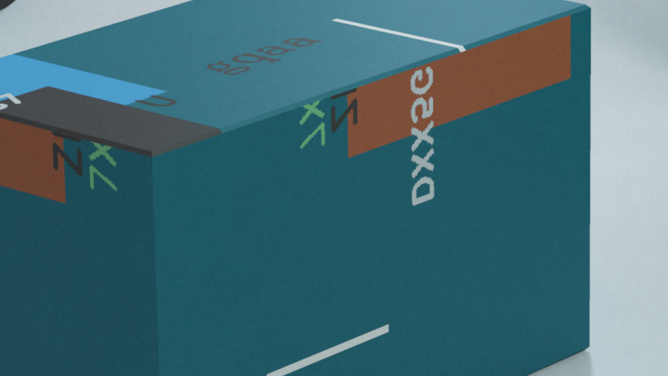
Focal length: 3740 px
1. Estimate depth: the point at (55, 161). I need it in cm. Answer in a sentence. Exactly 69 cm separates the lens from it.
The z-distance from the camera to the point at (55, 161) is 69 cm.
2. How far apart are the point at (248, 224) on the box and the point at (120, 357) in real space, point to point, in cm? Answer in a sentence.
The straight-line distance between the point at (248, 224) on the box and the point at (120, 357) is 3.4 cm.
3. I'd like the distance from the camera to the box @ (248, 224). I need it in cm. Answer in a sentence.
The range from the camera to the box @ (248, 224) is 69.6 cm.
